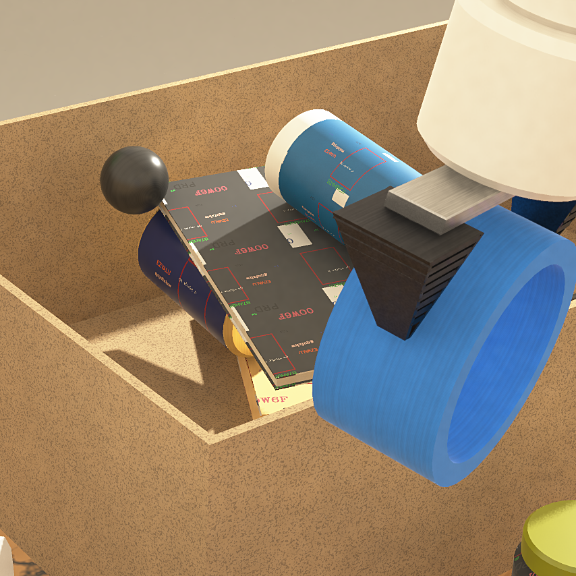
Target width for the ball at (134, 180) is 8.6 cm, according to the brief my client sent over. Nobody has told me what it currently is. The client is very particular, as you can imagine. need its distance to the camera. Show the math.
Real span ≈ 4.6 cm
Opposite edges: (100, 180), (168, 180)
Apparent span = 168 - 100 = 68 px
Focal length ≈ 1730 px
Distance = focal length * real span / apparent span = 1730 * 4.6 / 68 = 117.0 cm
